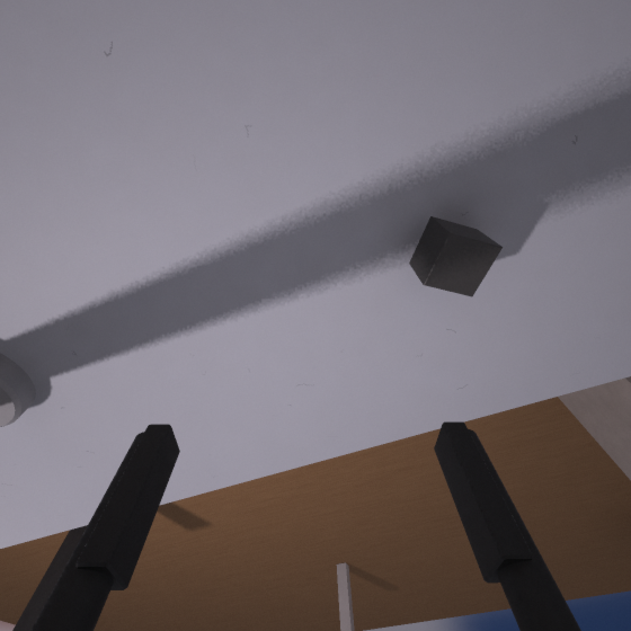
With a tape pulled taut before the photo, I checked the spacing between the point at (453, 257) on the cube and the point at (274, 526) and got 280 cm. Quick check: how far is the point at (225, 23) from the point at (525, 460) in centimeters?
253.5 cm
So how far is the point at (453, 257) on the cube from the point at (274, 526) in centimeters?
280 cm
